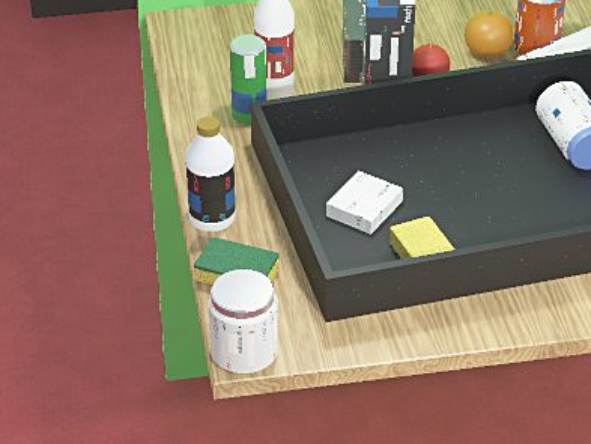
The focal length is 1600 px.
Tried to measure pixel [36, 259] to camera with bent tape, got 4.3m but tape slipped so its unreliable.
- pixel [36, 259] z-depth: 3.5m.
